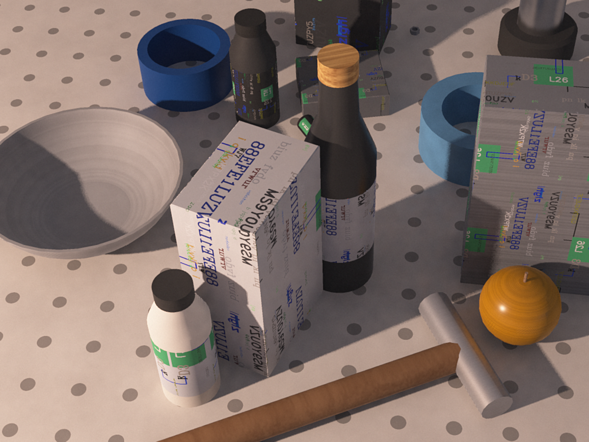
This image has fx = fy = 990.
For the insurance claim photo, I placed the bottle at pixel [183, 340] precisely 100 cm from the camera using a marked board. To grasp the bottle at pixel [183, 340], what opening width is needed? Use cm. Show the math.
Depth ≈ 100.0 cm (as stated)
Edge pixels: (152, 343), (213, 332)
Size in pixels = √((213 - 152)² + (343 - 332)²) = 62 px
Real size = depth · size in pixels / focal length = 100.0 · 62 / 990 = 6.3 cm
